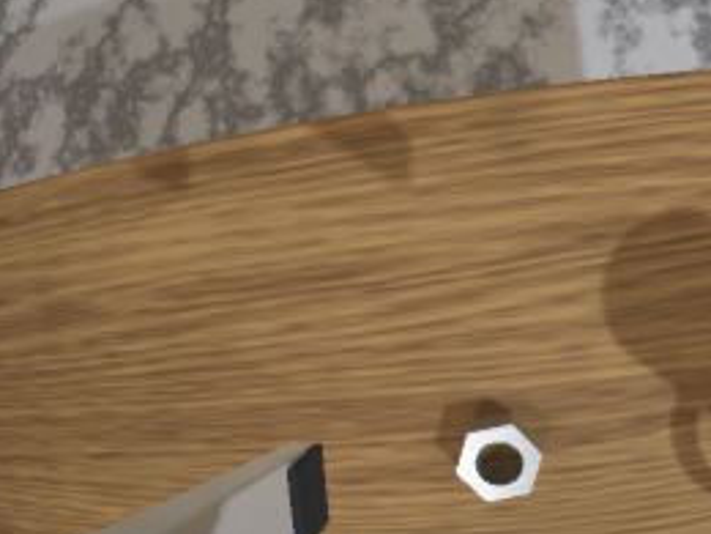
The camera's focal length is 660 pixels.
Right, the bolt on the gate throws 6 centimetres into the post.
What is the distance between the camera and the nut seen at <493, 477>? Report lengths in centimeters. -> About 26.7 centimetres.
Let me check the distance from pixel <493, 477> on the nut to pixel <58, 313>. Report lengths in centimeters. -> Just about 23.6 centimetres.
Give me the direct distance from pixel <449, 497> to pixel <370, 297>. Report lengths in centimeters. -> About 9.7 centimetres apart.
